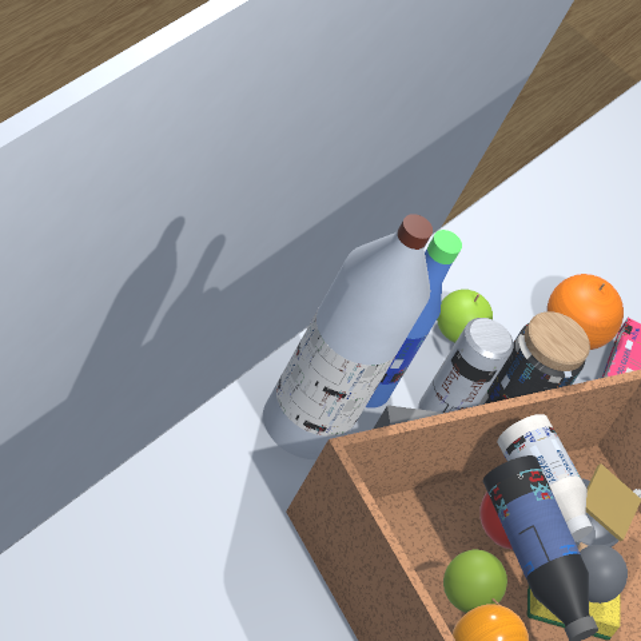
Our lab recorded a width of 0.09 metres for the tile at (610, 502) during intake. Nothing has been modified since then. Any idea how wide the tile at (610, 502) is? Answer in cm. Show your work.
True size = 9.0 cm (from the question)
So the width is 9.0 cm.
